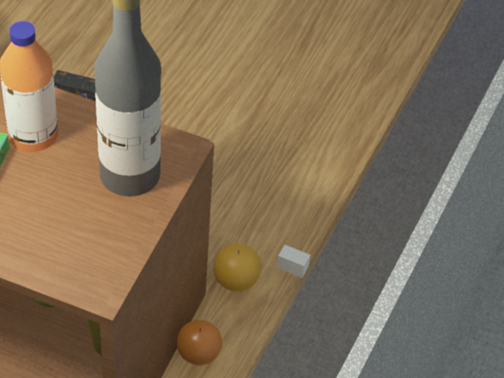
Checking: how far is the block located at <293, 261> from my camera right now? 195cm.
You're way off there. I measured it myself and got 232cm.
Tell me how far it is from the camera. 232cm.
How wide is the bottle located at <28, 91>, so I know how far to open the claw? 7cm.
